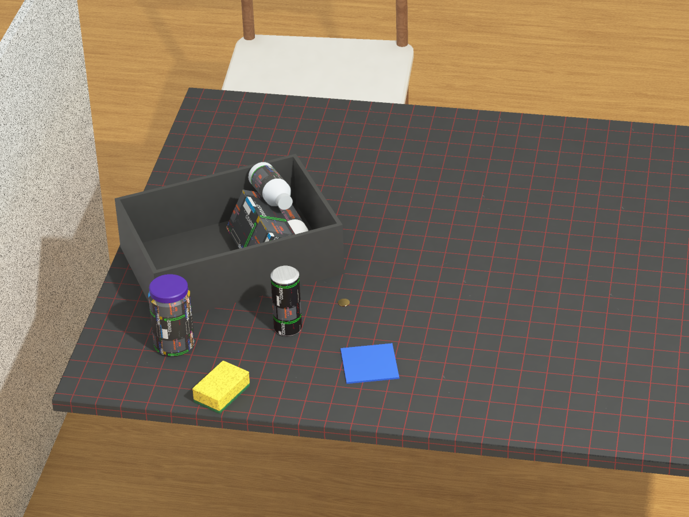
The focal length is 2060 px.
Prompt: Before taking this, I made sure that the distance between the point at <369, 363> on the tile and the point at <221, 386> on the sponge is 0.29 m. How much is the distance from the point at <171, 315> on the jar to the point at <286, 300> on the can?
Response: ~0.22 m

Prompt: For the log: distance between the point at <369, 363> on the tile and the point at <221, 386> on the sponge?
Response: 0.29 m

